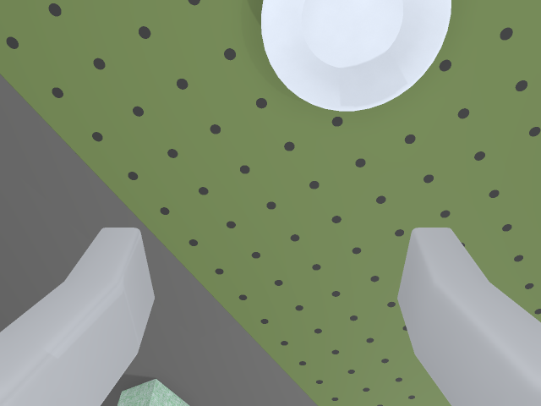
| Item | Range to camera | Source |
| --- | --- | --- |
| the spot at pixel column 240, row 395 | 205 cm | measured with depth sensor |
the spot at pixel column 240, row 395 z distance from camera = 205 cm.
